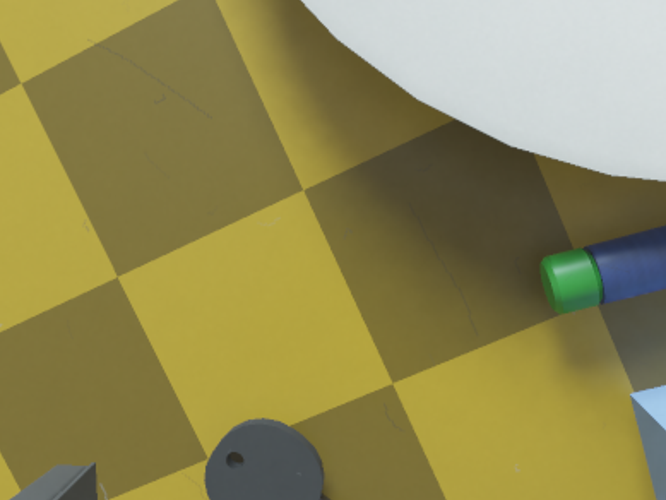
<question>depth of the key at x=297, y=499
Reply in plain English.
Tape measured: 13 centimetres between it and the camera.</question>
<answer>The depth is 13 centimetres.</answer>
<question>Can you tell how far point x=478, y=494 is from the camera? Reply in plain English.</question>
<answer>It's 12.8 centimetres away.</answer>
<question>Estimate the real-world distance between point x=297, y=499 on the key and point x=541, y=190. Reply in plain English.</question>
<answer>8.1 centimetres</answer>
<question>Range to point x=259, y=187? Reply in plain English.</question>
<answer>12.6 centimetres from the camera.</answer>
